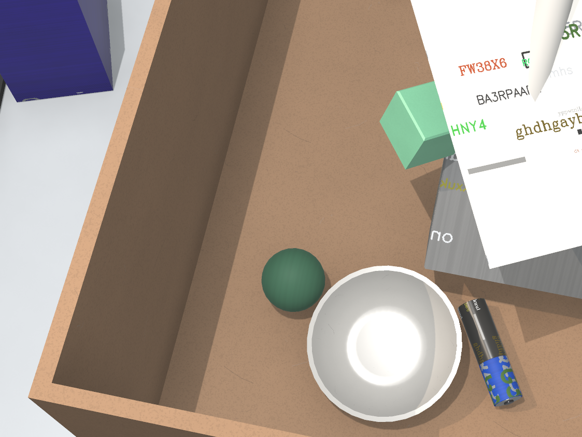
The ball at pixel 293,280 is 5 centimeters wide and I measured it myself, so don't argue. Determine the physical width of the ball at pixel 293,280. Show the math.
Physical size = 5.0 cm, as given
Answer: 5.0 cm
